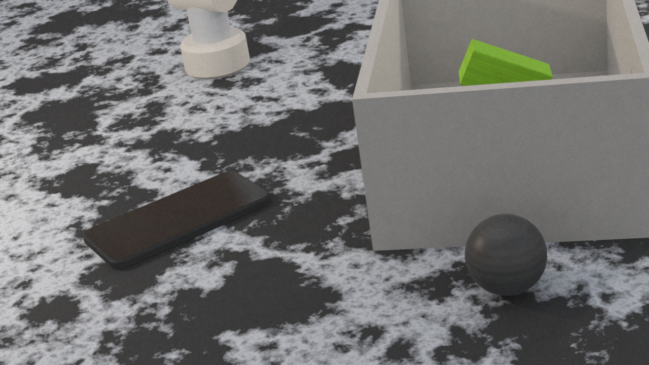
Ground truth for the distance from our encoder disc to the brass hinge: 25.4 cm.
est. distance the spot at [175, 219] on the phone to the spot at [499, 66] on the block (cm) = 27.8
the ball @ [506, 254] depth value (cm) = 68.7
